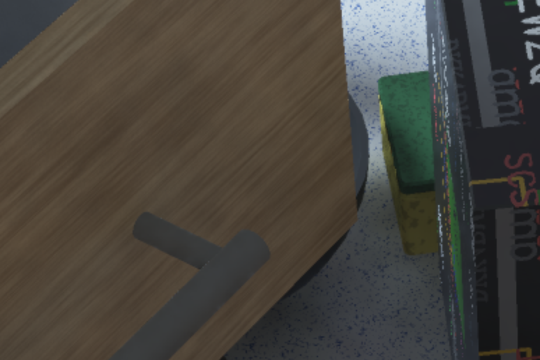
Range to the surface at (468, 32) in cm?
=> It's 99.4 centimeters away.
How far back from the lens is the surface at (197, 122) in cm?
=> The surface at (197, 122) sits about 88 centimeters away.
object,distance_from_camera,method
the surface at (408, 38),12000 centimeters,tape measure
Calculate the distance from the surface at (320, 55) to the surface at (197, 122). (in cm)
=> 5.6 centimeters or so.
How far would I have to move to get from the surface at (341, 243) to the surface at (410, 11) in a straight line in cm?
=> It comes to 17.1 centimeters.
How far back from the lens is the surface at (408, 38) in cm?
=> That 12000 centimeters doesn't fit this picture. I'd estimate 130.3 centimeters.
